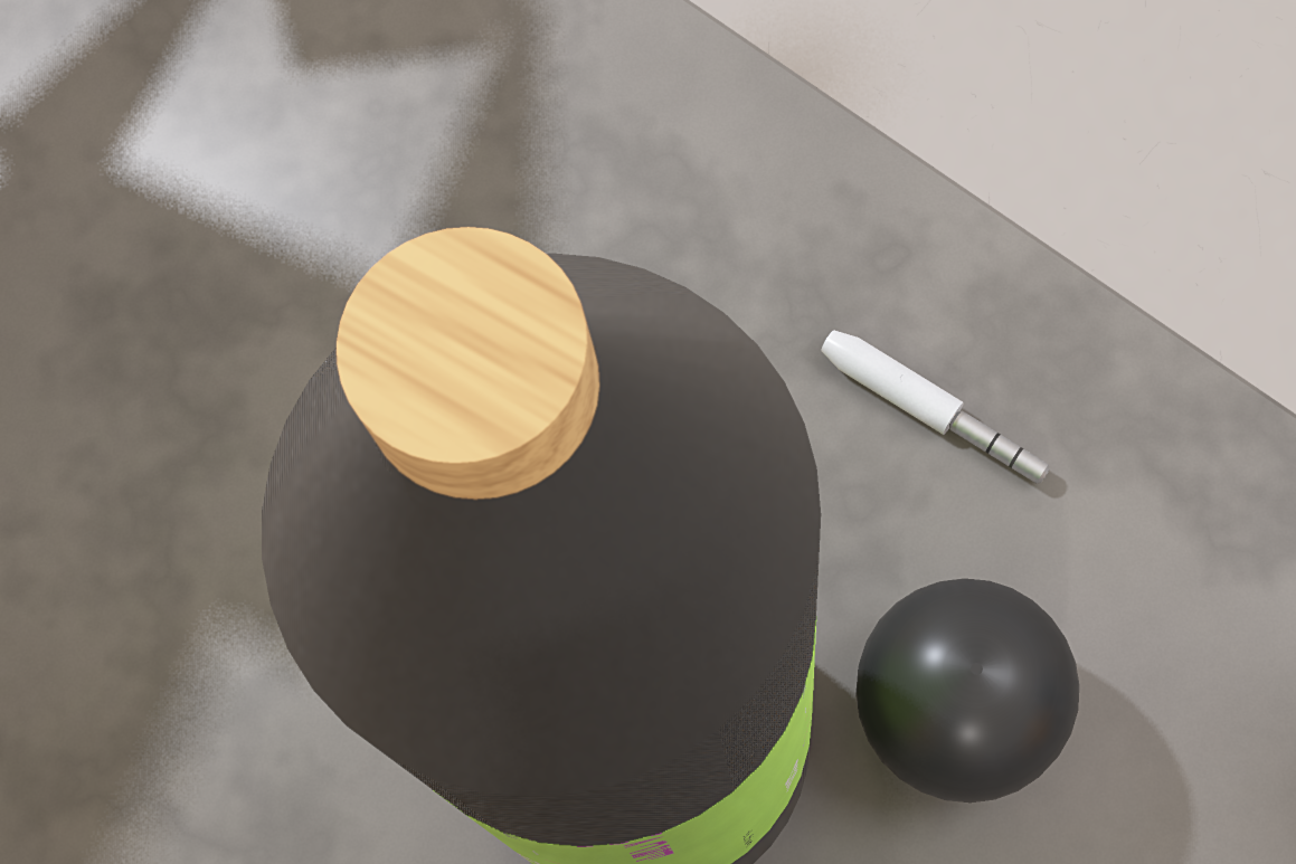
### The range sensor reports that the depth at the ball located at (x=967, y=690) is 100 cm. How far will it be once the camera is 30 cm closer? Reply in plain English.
That comes to 70 cm.

